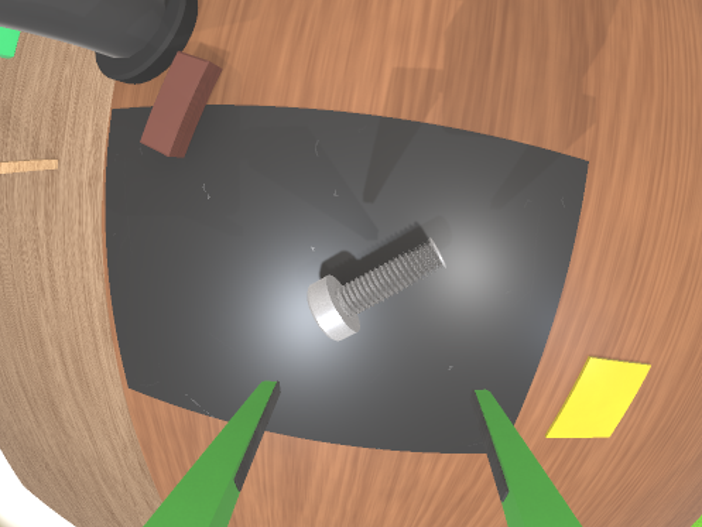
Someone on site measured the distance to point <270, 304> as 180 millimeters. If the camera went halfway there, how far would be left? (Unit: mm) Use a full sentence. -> That would be 90 millimeters.
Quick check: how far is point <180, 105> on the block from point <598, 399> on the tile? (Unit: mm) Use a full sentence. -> The vector from point <180, 105> on the block to point <598, 399> on the tile has a length of 312 millimeters.
